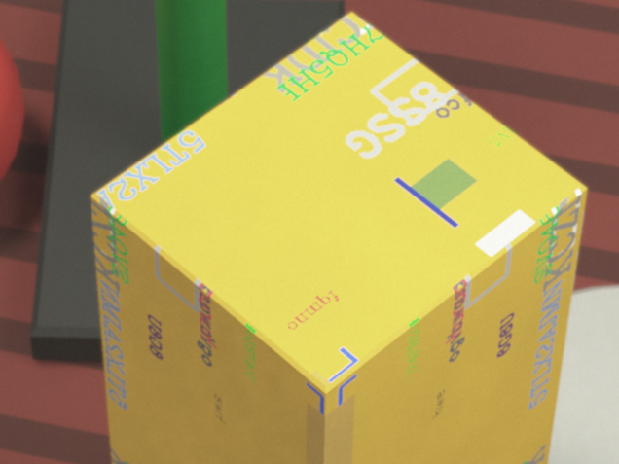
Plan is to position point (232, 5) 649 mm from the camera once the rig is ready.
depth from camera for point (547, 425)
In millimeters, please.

606

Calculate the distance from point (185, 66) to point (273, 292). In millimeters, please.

227

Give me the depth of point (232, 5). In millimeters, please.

825

